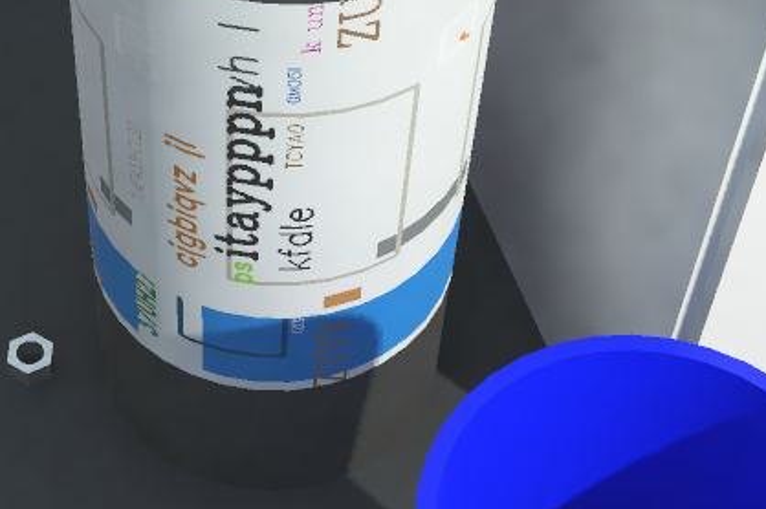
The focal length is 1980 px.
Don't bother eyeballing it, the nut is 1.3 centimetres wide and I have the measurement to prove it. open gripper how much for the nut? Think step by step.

Real size = 1.3 cm (as stated)
So the width is 1.3 cm.
